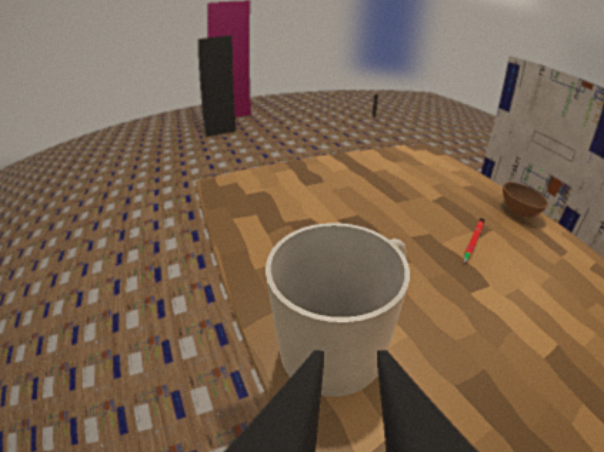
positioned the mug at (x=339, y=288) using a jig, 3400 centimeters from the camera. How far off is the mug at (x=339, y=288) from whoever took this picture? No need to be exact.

It looks closer to 25 centimeters, so I'd double-check that 3400 centimeters.

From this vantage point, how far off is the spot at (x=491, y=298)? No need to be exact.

27 centimeters

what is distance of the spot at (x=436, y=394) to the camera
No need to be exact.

19 centimeters

